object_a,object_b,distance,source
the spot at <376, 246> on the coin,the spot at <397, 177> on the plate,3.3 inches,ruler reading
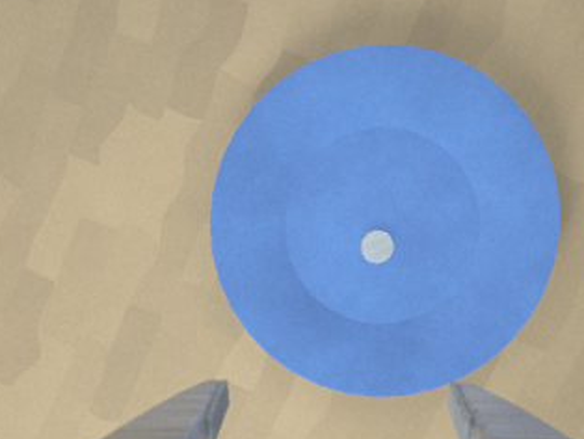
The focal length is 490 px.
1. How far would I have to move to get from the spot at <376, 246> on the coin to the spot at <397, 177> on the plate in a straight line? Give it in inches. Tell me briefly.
Using the given value, 3.3 inches.
